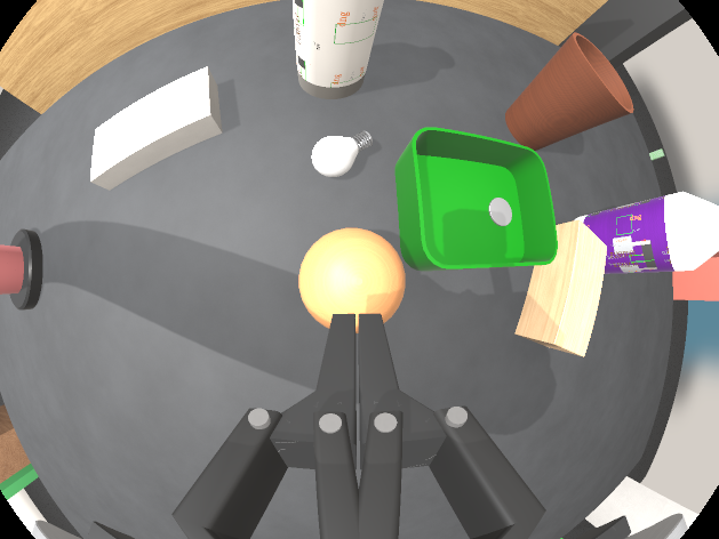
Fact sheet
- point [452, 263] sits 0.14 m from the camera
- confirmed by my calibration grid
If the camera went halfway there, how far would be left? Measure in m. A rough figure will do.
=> 0.07 m
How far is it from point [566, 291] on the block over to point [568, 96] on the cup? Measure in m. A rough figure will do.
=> 0.11 m
